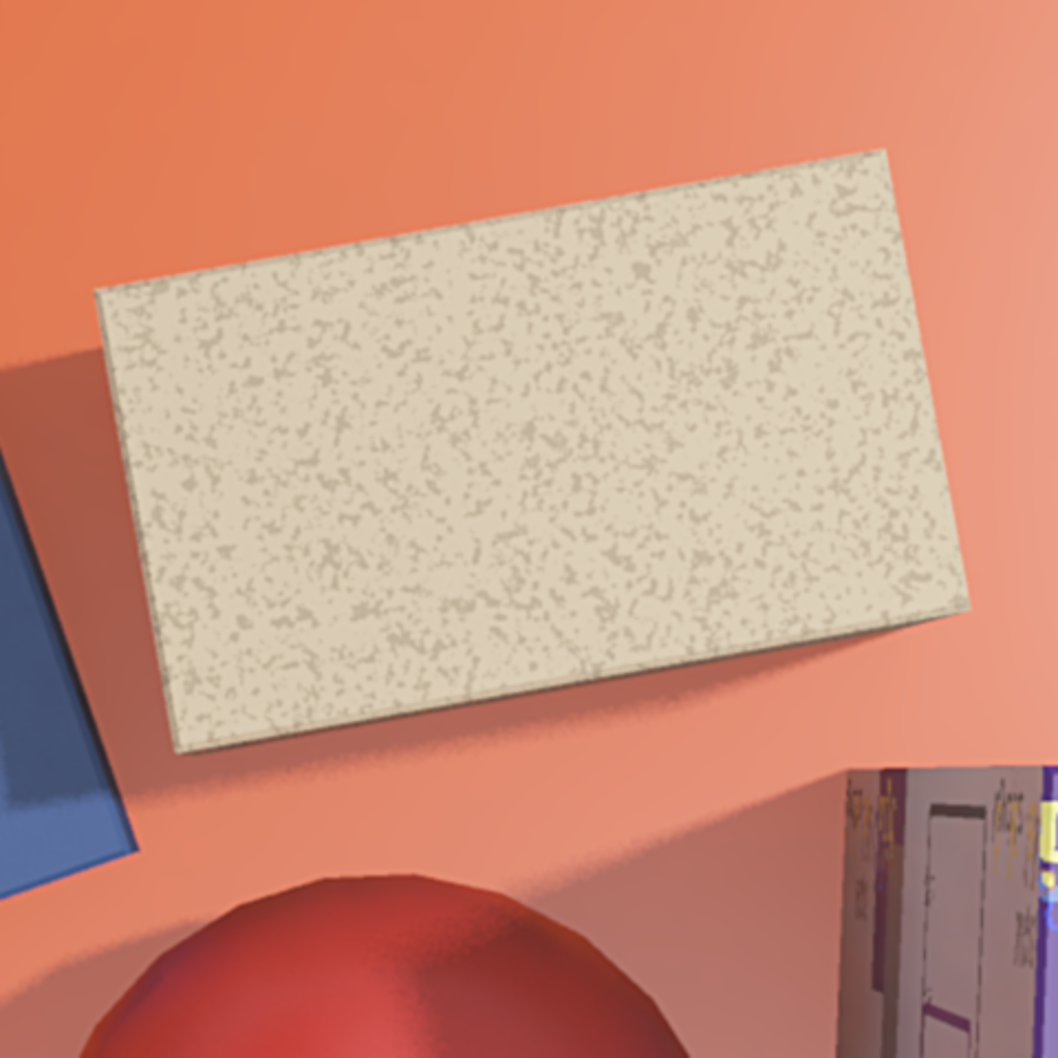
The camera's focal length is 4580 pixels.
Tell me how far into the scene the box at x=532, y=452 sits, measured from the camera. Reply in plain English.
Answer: The box at x=532, y=452 sits 486 mm from the camera.
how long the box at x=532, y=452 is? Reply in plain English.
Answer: The longest visible dimension of the box at x=532, y=452 is 85 mm.
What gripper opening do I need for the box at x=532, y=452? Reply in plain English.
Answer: The box at x=532, y=452 has a width of 51 mm.
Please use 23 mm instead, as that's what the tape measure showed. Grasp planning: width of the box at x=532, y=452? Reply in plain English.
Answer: The width of the box at x=532, y=452 is 23 mm.
